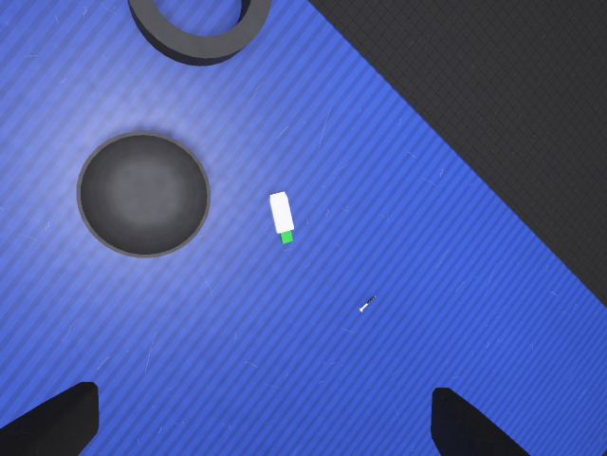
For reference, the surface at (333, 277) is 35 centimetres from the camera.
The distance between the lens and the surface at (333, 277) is 35 centimetres.
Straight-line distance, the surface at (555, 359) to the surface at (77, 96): 44 centimetres.
